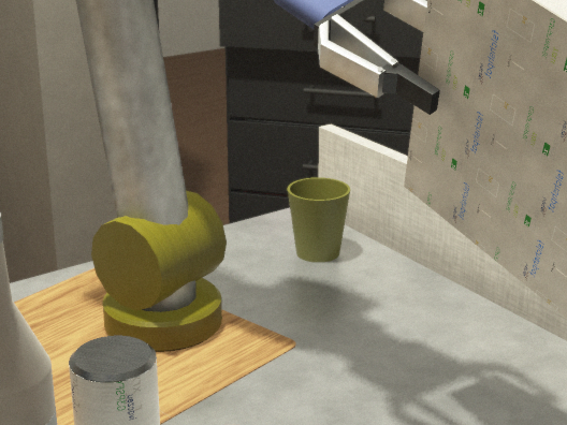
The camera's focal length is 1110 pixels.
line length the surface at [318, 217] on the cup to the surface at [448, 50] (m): 0.492
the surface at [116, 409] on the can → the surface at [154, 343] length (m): 0.238
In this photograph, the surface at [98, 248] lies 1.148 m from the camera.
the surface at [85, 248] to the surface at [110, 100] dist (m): 1.194
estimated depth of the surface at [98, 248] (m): 1.148
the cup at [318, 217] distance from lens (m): 1.324
